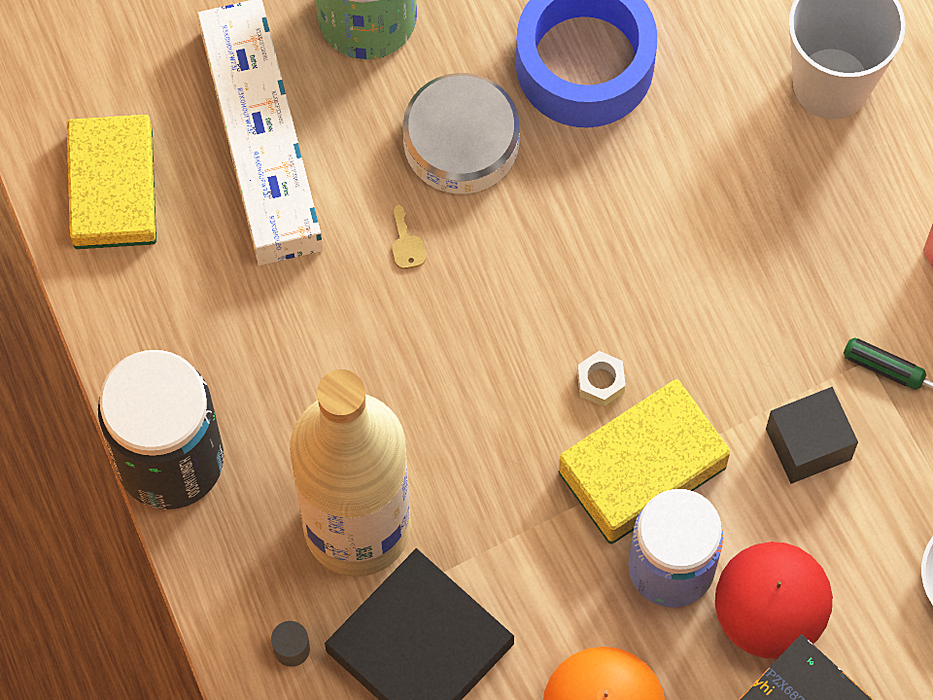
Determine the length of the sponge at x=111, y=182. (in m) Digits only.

0.1

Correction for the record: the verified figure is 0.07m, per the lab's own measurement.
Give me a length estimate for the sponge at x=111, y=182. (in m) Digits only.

0.07

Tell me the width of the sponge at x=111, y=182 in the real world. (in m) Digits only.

0.05

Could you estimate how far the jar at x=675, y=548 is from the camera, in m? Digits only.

1.63

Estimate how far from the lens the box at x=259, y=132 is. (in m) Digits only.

1.76

